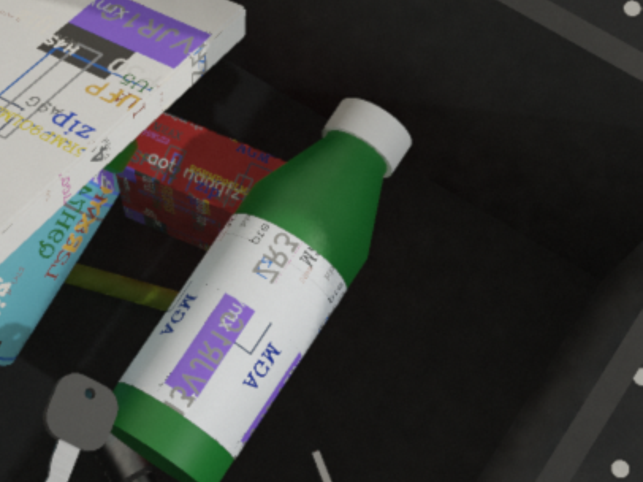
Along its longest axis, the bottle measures 6 inches.
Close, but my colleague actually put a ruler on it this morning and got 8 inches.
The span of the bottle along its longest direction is 8 inches.
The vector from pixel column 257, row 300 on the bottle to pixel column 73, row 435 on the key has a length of 4 inches.
